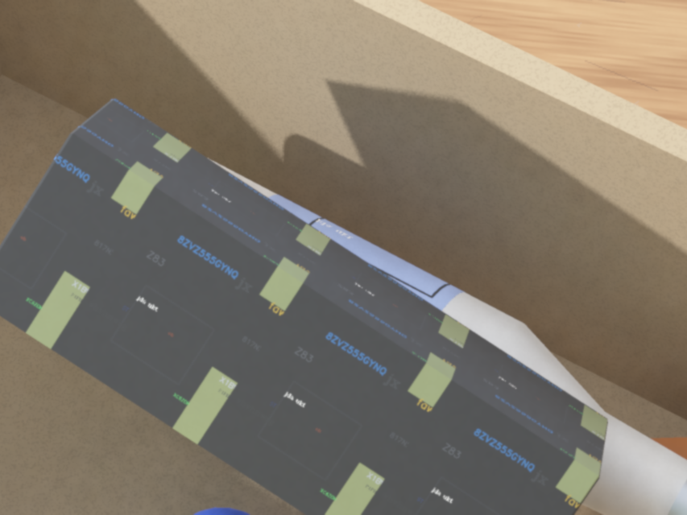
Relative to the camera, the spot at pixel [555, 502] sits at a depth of 1019 millimeters.
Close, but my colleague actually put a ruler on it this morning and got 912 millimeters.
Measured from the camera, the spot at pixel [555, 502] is 912 millimeters away.
